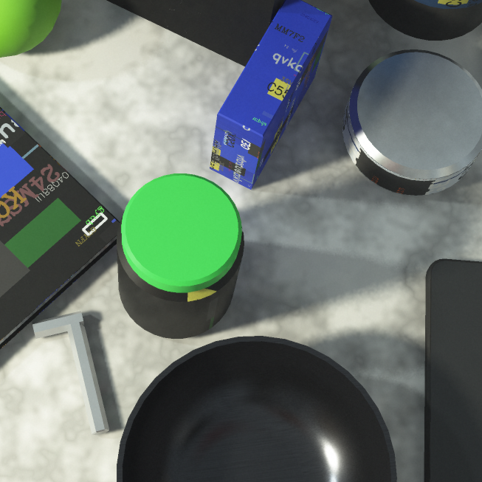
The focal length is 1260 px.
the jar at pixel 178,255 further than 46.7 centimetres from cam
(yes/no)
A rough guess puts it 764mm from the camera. Yes
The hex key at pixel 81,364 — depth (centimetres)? 70.4
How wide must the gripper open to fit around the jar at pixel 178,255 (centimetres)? 6.5
